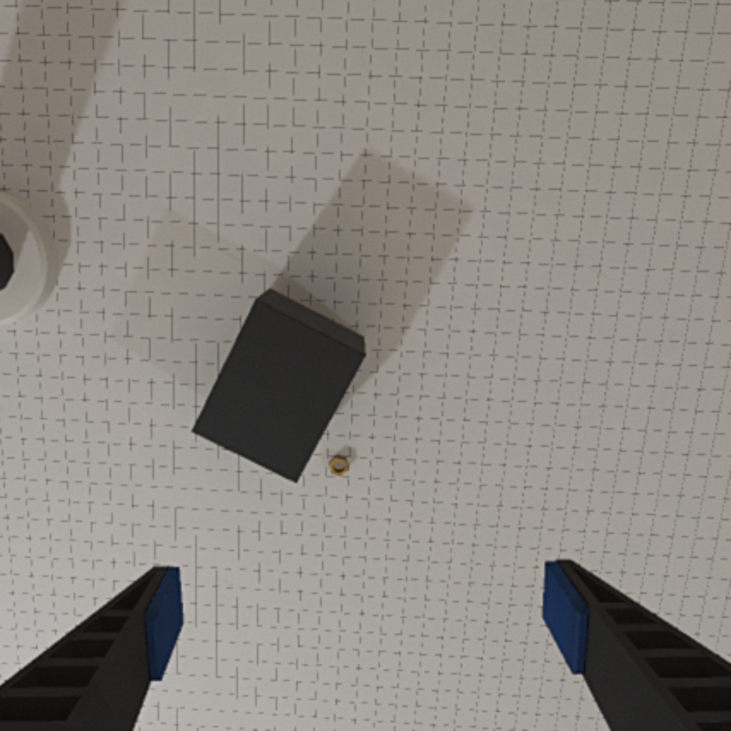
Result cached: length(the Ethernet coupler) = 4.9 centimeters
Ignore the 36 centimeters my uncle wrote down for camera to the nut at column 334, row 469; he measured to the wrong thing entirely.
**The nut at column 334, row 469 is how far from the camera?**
45.1 centimeters.

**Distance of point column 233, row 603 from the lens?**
47.8 centimeters.

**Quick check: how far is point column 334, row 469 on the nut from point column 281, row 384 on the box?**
10.4 centimeters.

